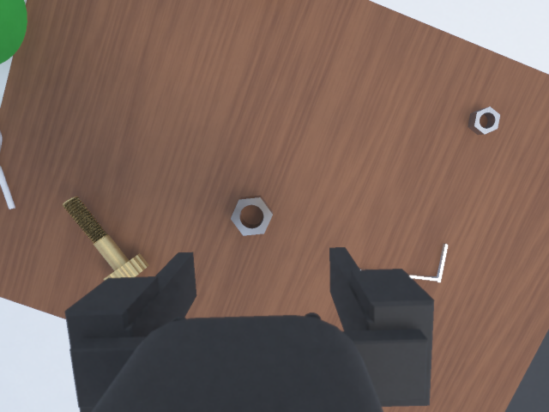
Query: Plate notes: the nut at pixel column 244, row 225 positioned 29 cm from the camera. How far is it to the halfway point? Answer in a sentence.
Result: Going by the figure you gave, it's 14.5 cm.
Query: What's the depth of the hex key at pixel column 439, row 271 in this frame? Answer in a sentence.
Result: The z-distance from the camera to the hex key at pixel column 439, row 271 is 30.6 cm.
